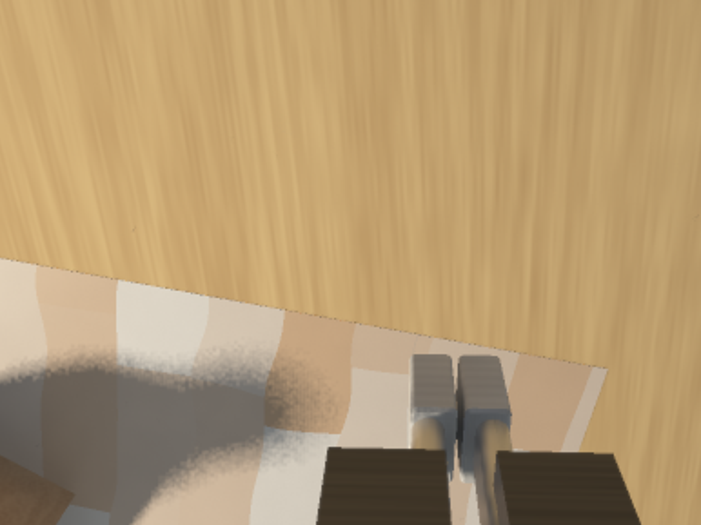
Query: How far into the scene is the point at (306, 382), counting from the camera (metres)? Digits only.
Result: 0.229
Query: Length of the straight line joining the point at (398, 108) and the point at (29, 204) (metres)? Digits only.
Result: 0.116
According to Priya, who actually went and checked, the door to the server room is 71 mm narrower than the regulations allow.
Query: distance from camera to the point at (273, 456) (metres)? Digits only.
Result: 0.245
